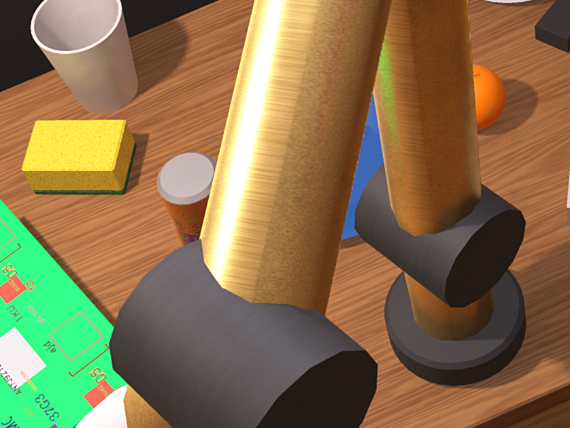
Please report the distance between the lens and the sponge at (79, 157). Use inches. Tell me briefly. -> Maybe 52.5 in.
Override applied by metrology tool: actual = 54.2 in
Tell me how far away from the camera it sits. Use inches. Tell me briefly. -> From what you told me, 54.2 in.
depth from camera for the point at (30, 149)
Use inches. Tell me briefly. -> That's 54.9 in.
